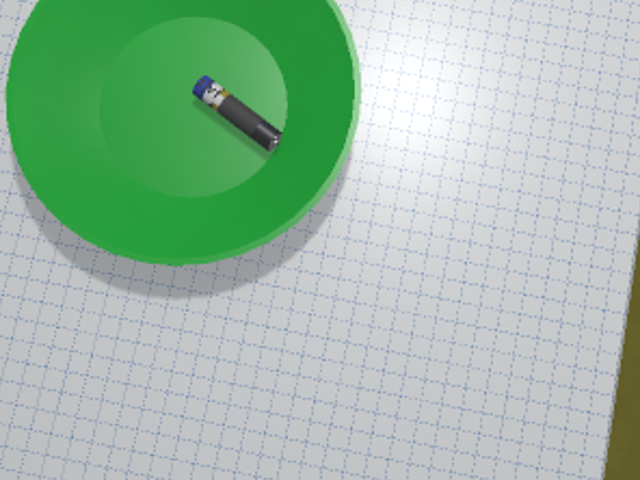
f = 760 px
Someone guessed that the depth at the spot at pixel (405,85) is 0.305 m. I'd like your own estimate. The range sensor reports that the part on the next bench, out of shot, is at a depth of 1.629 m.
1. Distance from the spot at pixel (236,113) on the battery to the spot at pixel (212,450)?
0.148 m.
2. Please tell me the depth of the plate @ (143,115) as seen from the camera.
0.353 m.
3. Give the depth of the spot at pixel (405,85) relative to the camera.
0.355 m.
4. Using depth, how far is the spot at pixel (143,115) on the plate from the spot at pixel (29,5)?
0.081 m.
